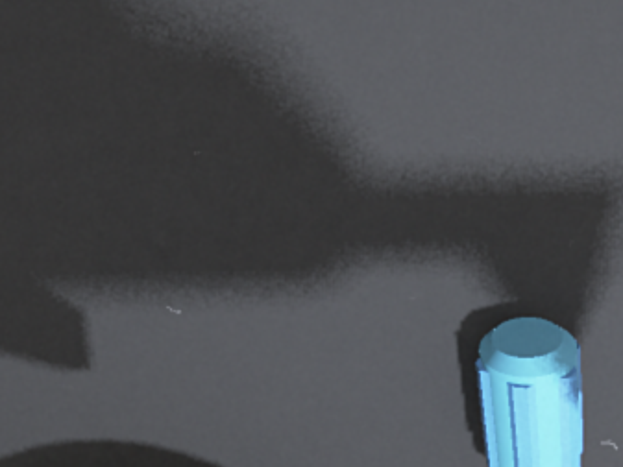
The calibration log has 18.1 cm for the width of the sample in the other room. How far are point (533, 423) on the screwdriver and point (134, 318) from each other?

around 9.7 cm

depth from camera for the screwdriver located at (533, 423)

around 14.9 cm

